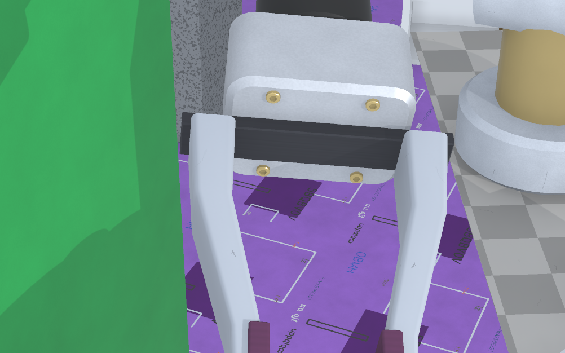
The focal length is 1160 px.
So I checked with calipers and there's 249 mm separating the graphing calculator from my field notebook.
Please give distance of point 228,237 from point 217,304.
21 mm
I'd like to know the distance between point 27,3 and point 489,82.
264 mm
